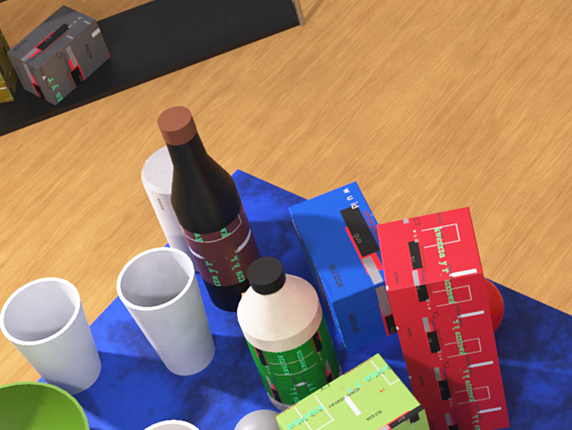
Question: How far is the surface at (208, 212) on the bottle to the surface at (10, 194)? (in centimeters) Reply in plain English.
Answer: Estimated: 124.7 centimeters.

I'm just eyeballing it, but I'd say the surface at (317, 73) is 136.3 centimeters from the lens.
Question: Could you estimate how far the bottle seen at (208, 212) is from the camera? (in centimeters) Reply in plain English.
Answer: I'd estimate 119.8 centimeters.

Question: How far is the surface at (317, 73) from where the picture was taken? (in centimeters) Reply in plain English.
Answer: Around 240.9 centimeters.

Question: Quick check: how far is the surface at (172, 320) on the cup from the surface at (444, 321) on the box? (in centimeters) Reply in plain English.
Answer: It comes to 26.7 centimeters.

